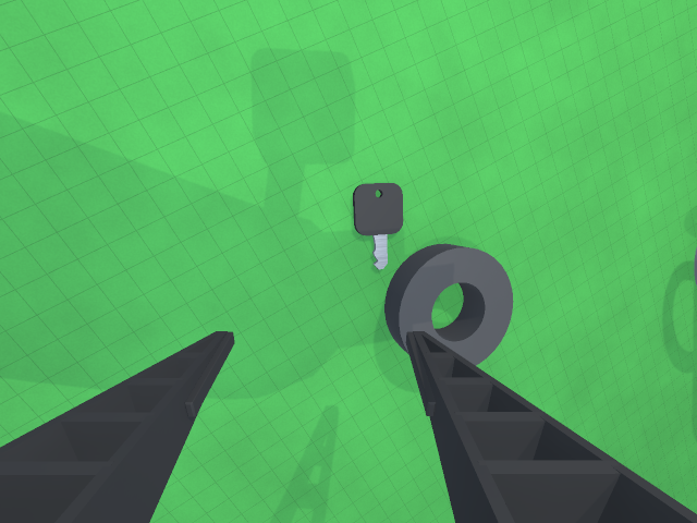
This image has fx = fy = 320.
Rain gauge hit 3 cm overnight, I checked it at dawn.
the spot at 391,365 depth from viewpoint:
18.2 cm
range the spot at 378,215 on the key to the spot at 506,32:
12.1 cm
